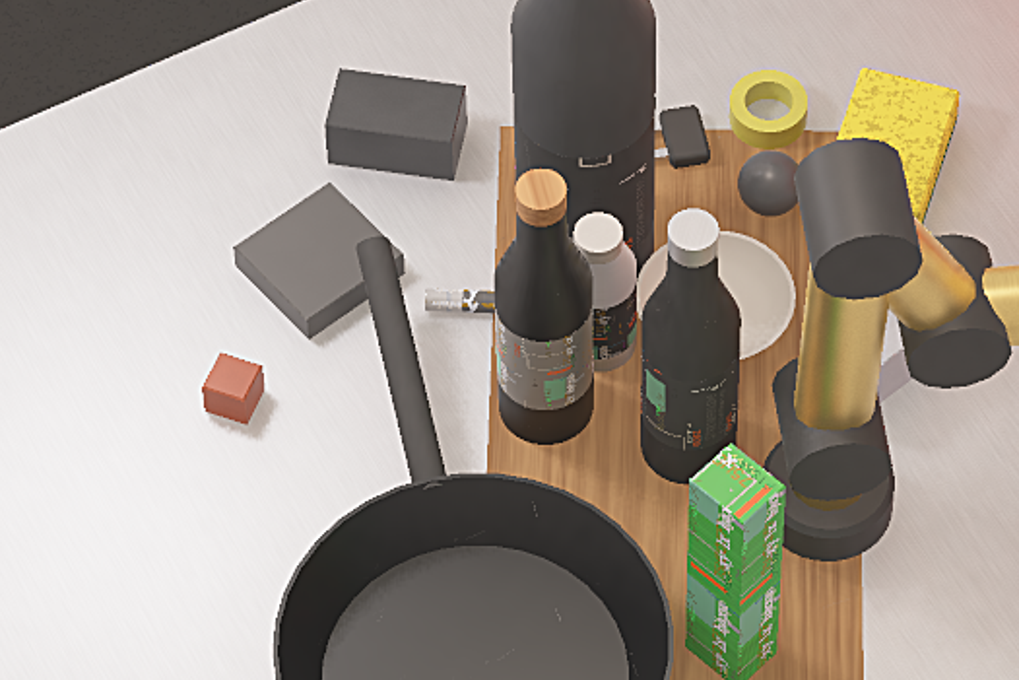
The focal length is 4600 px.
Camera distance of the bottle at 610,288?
Roughly 2.84 metres
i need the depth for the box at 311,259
Roughly 2.93 metres
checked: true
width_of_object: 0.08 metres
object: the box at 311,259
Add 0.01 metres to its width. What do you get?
0.09 metres
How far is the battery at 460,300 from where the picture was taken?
Roughly 2.79 metres
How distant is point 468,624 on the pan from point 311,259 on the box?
Roughly 0.27 metres
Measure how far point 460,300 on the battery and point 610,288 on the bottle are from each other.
Roughly 0.12 metres
